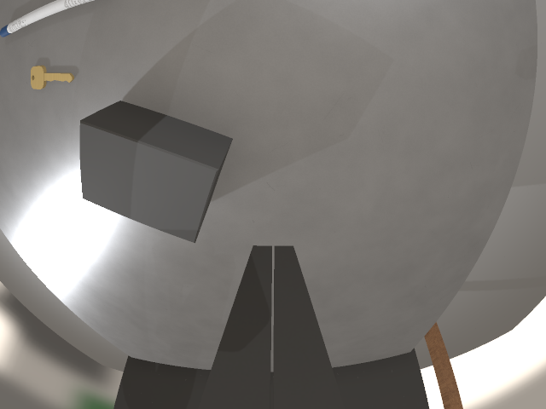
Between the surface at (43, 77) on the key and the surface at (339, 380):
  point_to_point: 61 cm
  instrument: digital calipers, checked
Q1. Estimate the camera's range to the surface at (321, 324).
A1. Depth: 27.7 cm.

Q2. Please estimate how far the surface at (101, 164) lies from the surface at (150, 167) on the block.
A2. 3.2 cm

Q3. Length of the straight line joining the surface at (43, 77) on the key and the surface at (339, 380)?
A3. The stated value is 61 cm.

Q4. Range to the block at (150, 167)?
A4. It's 10.5 cm away.

